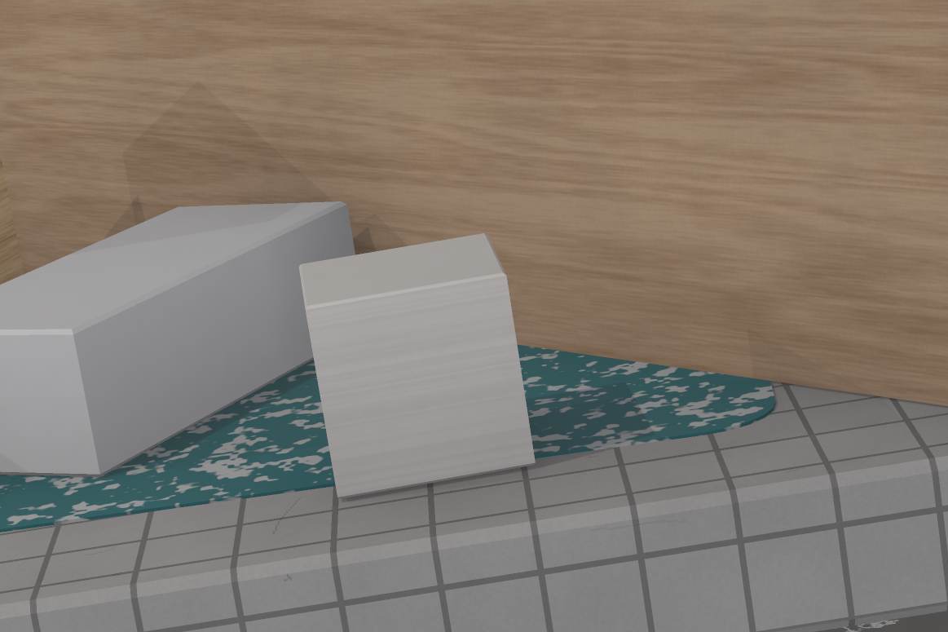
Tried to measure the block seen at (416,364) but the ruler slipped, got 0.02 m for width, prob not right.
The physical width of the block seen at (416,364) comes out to 0.038 m.
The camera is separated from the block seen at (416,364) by 0.547 m.
